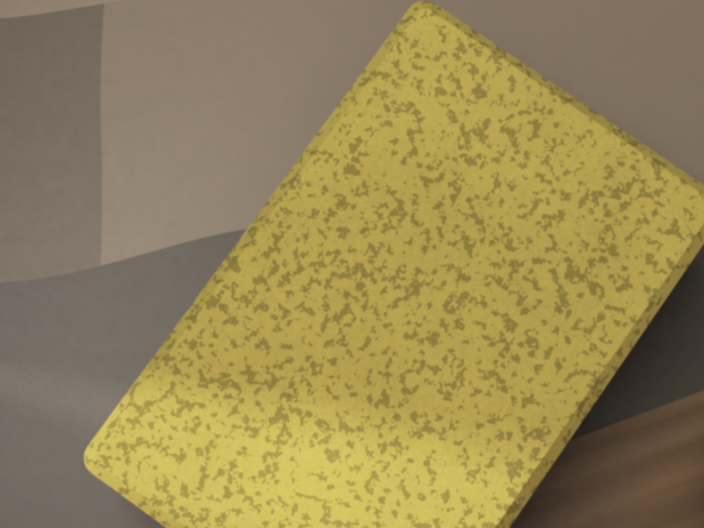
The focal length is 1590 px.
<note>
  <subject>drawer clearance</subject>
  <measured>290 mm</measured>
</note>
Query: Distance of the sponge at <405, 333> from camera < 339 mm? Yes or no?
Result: Yes
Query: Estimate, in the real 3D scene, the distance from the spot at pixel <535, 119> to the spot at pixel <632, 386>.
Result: 61 mm
